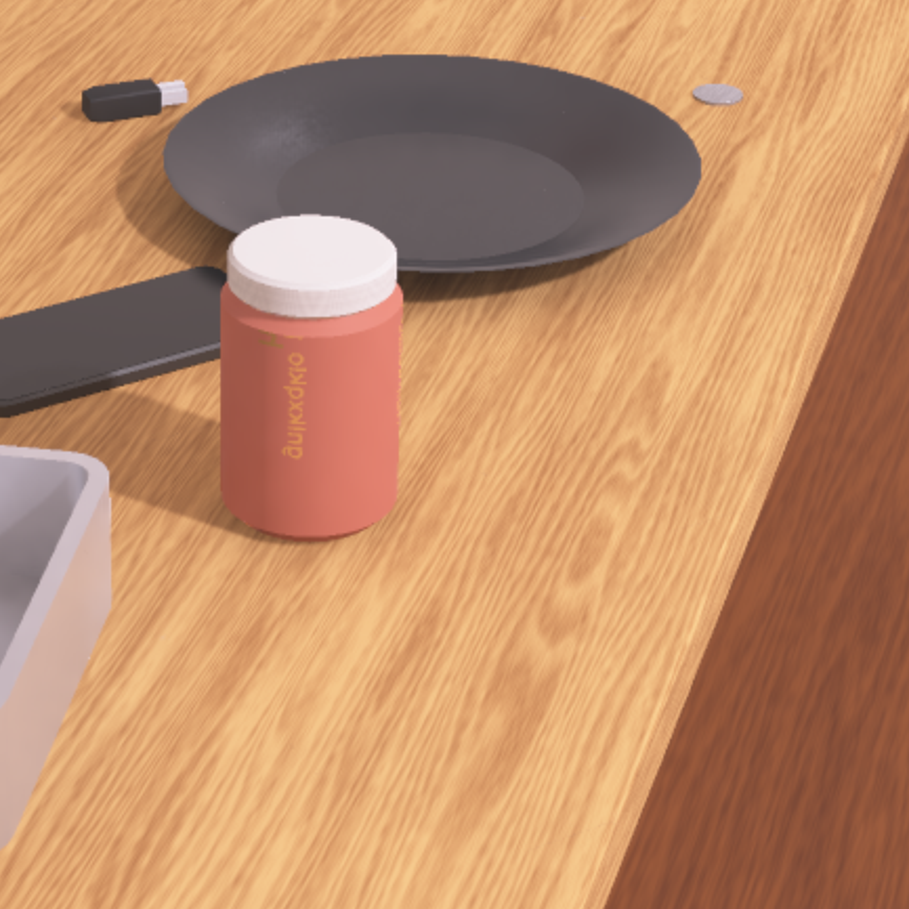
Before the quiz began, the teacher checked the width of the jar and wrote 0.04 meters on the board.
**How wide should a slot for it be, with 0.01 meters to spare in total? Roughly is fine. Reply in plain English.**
It works out to 0.05 meters.

